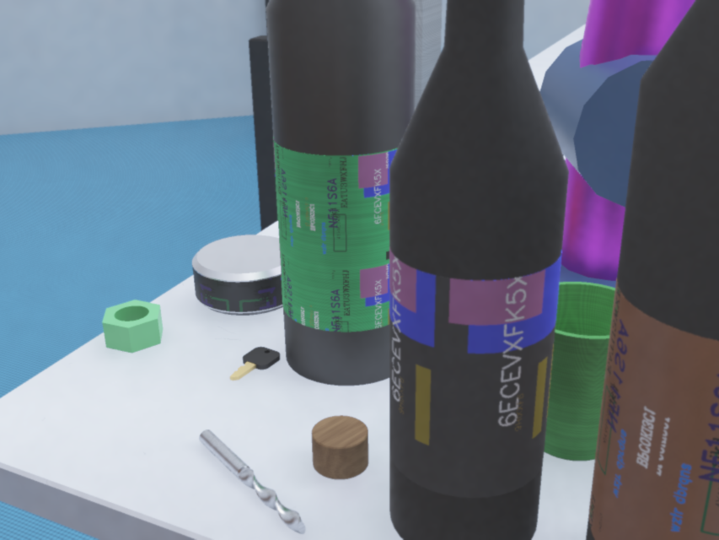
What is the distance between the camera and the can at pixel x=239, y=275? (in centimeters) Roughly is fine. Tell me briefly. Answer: 64 cm.
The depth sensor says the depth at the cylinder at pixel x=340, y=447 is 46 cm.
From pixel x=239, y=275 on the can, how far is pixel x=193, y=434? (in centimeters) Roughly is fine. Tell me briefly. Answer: Straight line: 16 cm.
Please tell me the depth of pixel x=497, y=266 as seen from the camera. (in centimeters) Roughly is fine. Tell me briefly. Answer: The depth is 35 cm.
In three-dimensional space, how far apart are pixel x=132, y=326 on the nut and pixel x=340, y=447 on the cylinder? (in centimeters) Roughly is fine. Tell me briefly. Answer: It comes to 20 cm.
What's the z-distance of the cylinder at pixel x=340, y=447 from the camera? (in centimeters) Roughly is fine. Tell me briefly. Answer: 46 cm.
